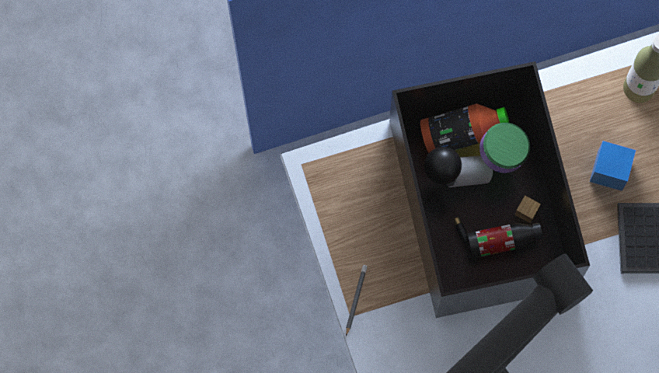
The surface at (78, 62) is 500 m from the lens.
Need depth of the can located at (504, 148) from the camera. 2.9 m
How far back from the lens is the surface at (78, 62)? 500 m can't be right. It looks like about 3.86 m.
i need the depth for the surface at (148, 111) 3.82 m
